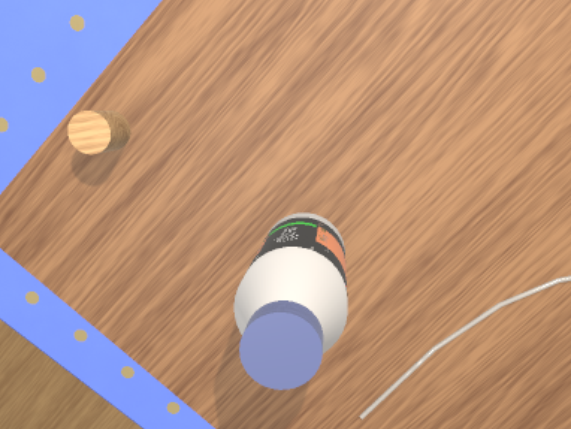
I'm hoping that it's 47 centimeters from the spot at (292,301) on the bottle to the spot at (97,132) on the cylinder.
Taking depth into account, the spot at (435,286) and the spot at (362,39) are 15 centimeters apart.
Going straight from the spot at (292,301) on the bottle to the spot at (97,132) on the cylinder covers 16 centimeters.
